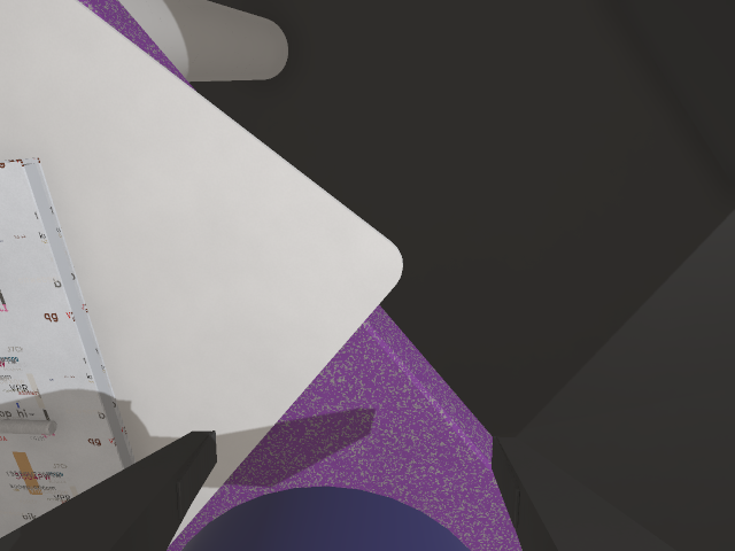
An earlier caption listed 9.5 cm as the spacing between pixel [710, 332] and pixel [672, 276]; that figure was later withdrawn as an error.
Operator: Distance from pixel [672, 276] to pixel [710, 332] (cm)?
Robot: 12.7 cm
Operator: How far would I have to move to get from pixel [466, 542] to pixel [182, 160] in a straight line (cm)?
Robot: 22.4 cm
